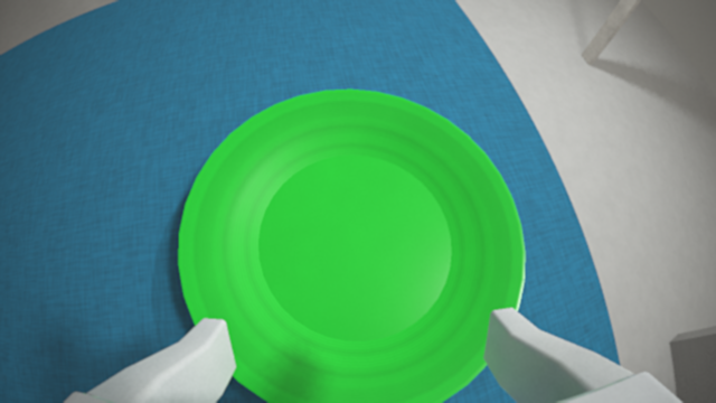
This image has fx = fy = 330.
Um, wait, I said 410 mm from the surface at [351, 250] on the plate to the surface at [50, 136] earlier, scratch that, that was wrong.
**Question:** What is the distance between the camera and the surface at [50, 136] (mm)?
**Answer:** 224 mm.

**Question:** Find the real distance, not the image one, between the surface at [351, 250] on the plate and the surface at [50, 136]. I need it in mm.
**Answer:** 321 mm.

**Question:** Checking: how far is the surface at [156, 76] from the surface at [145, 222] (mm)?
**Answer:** 153 mm.

